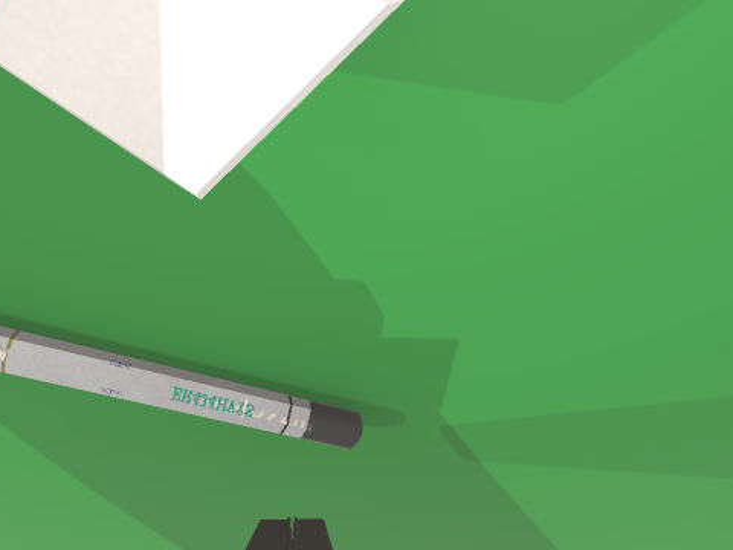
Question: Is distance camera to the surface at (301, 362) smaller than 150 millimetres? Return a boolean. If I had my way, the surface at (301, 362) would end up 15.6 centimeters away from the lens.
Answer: True

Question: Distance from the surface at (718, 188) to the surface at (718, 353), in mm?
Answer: 45 millimetres

